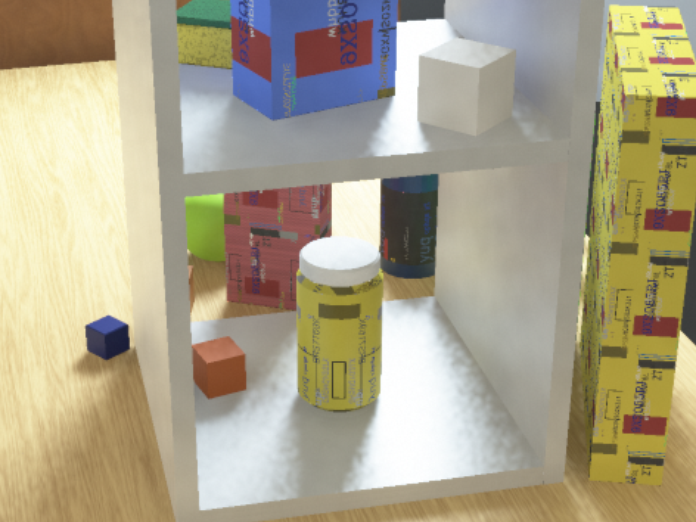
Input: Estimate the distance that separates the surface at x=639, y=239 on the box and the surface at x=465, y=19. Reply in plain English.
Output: Straight line: 26.4 centimeters.
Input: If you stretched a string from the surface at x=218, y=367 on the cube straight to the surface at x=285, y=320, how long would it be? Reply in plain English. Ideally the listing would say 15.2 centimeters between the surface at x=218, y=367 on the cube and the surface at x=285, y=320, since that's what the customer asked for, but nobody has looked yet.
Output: I'd say 14.3 centimeters.
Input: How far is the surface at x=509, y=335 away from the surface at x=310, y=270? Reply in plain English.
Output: roughly 16.8 centimeters
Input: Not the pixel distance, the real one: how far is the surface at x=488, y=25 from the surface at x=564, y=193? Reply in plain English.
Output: Around 18.5 centimeters.
